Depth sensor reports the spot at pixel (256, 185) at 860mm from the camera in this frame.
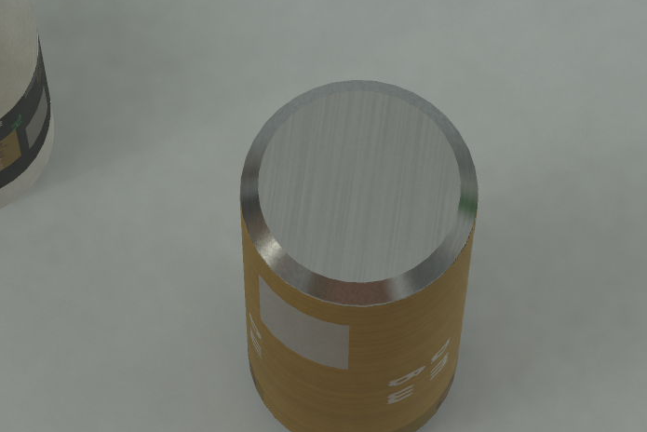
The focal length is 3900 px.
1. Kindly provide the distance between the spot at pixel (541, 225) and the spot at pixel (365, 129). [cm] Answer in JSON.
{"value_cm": 14.3}
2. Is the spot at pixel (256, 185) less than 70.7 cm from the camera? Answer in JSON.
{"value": false}
